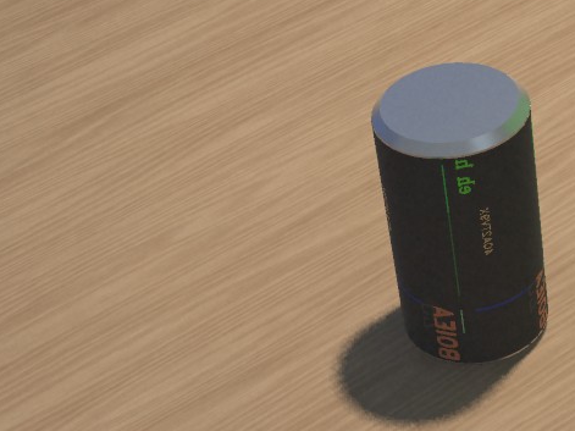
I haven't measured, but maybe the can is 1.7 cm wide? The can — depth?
62.7 cm

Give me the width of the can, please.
6.3 cm

